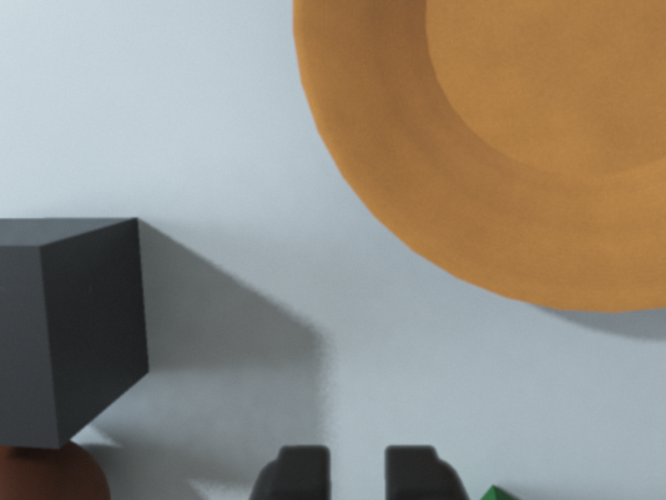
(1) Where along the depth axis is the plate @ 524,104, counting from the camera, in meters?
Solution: 0.174 meters
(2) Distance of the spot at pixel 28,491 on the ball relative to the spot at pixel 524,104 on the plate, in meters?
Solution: 0.179 meters
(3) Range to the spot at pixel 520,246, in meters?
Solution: 0.17 meters
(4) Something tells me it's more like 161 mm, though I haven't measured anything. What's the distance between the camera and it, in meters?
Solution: 0.17 meters
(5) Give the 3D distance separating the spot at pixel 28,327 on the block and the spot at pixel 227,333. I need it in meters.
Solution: 0.065 meters
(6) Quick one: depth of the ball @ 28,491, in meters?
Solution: 0.18 meters
